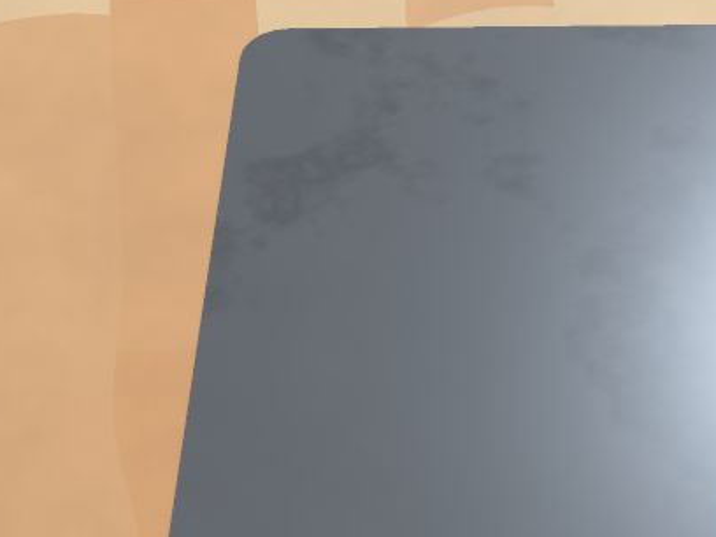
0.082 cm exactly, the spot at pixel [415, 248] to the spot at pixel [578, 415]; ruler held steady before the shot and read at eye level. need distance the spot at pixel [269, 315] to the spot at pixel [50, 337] about 0.064 metres
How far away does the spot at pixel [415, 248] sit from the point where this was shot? about 0.514 metres
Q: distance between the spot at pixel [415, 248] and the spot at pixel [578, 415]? It looks closer to 0.082 metres, so I'd double-check that 0.082 cm.
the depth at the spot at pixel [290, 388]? about 0.48 metres
